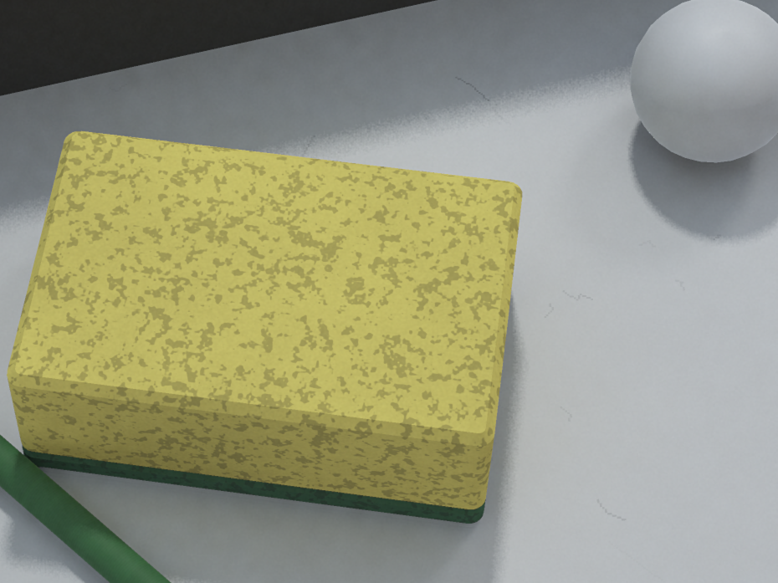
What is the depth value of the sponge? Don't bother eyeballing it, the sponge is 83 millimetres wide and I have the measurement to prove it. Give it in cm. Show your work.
Real span ≈ 8.3 cm (your figure)
Edge pixels: (25, 298), (502, 354)
Apparent span = √((502 - 25)² + (354 - 298)²) = 480 px
Focal length ≈ 2360 px
Distance from the camera = focal length × real span / apparent span = 2360 × 8.3 / 480 = 40.8 cm
